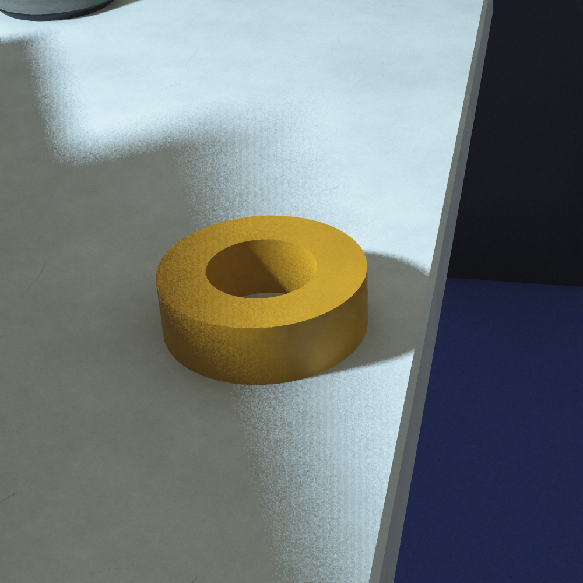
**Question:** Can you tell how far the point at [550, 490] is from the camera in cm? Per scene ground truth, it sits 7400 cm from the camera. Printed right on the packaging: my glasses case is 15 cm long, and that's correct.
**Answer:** About 139.2 cm, going by the photo. Is 7400 cm a typo?

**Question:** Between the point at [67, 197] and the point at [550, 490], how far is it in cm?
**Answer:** 108 cm

